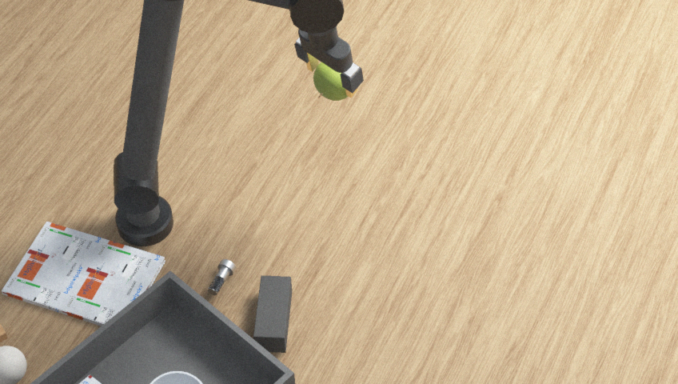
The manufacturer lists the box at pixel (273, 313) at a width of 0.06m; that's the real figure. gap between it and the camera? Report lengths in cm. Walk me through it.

Actual span ≈ 6.0 cm (as stated)
Edges: (256, 311), (288, 315)
Span in the image = √((288 - 256)² + (315 - 311)²) = 32 px
Focal length ≈ 1250 px
Depth = focal length × actual span / span in the image = 1250 × 6.0 / 32 = 234.4 cm
